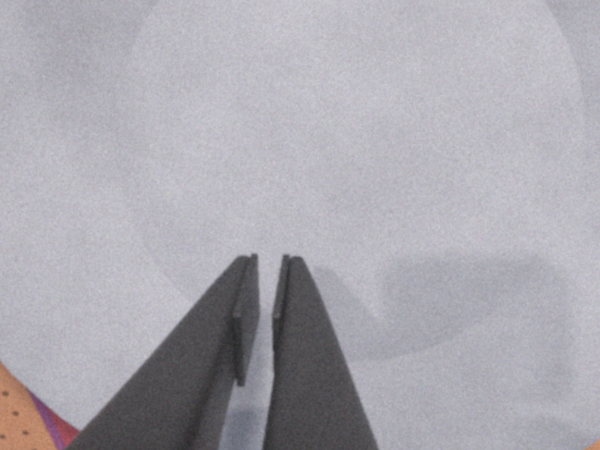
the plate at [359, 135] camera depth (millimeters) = 139
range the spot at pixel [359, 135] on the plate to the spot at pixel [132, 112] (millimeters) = 60
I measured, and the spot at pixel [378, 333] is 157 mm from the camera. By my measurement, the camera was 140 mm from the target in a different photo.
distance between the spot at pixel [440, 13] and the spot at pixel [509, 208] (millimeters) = 55
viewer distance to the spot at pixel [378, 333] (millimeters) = 157
